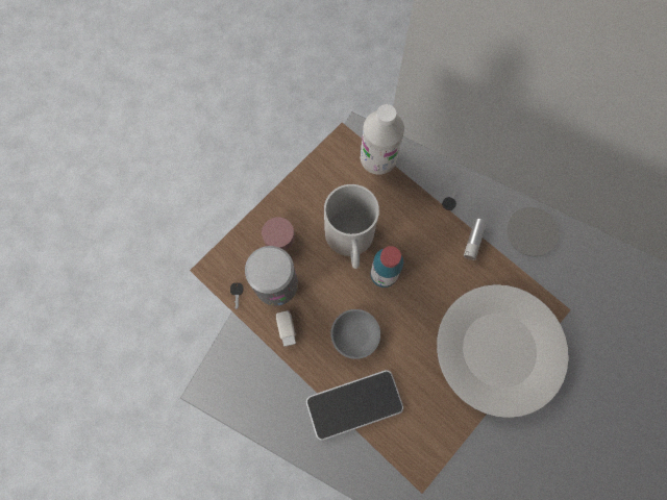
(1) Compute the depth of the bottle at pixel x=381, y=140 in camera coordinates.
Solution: 86.8 cm
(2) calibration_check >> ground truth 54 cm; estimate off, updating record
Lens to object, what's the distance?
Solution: 54 cm
